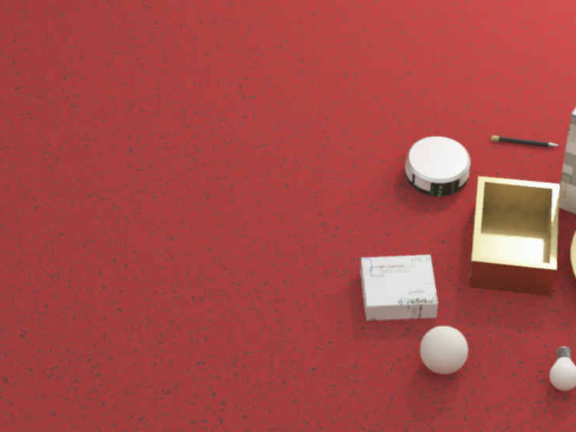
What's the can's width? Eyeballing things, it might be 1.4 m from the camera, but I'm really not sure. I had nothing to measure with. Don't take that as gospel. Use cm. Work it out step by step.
Depth ≈ 232.0 cm
Opposite edges: (405, 167), (469, 167)
Size in the image = 469 - 405 = 64 px
Focal length ≈ 1770 px
Real size = depth × size in the image / focal length = 232.0 × 64 / 1770 = 8.4 cm
